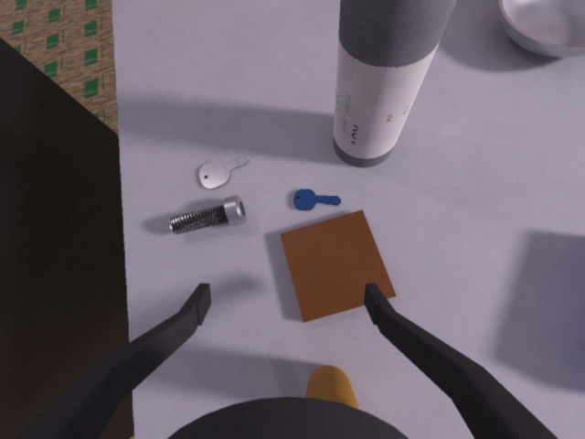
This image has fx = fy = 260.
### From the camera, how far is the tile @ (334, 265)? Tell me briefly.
Around 0.194 m.

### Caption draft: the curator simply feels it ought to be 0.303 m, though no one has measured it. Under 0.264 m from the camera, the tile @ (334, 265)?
Yep.

